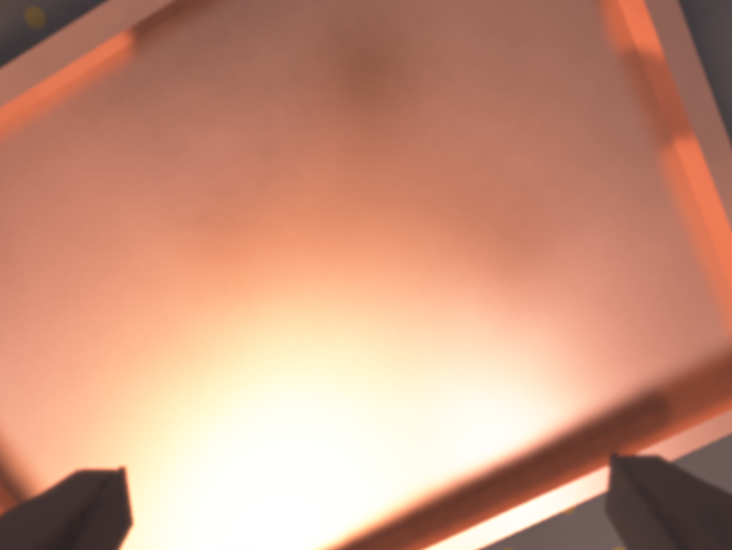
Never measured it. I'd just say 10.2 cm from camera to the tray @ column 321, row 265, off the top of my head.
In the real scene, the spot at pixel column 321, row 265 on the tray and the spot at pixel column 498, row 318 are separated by 4.3 cm, point to point.
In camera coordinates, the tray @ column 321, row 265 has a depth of 15.2 cm.
